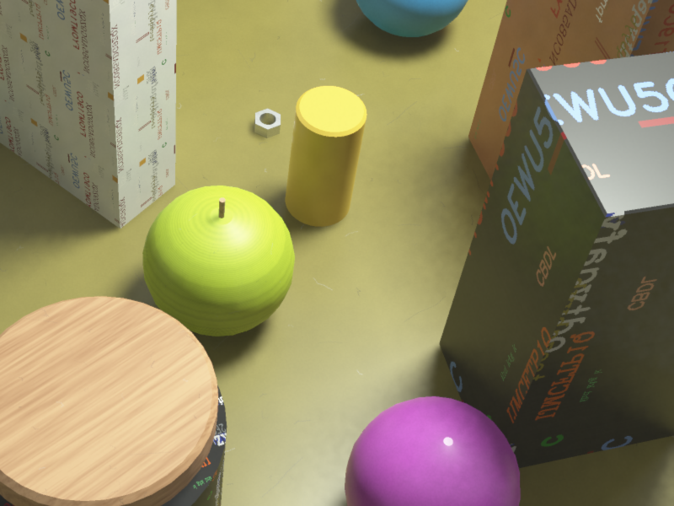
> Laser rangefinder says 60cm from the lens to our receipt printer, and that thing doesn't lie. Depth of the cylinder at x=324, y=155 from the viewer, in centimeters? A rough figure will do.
53cm
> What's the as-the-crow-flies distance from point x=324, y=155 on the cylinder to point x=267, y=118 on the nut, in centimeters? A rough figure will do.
9cm
